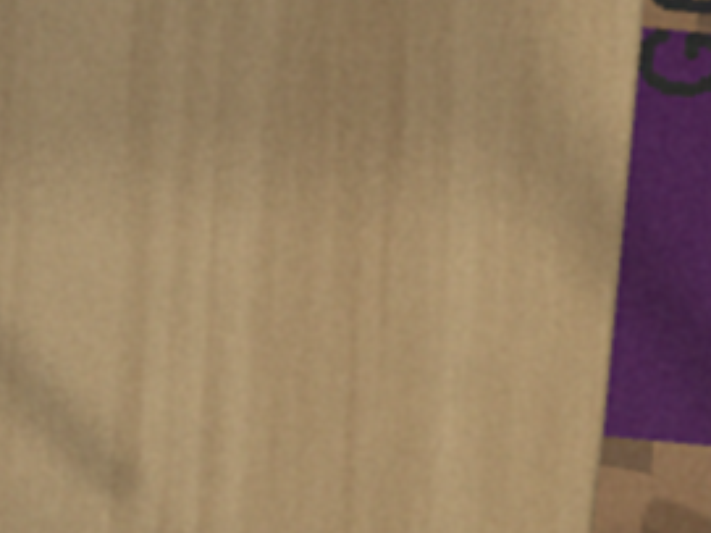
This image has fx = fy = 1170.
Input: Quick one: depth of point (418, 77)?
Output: 217 mm
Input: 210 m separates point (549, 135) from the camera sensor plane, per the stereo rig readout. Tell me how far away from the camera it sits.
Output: It looks closer to 210 mm, so I'd double-check that 210 m.
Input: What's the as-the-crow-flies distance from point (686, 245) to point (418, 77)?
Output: 57 mm
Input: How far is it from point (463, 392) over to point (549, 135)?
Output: 49 mm
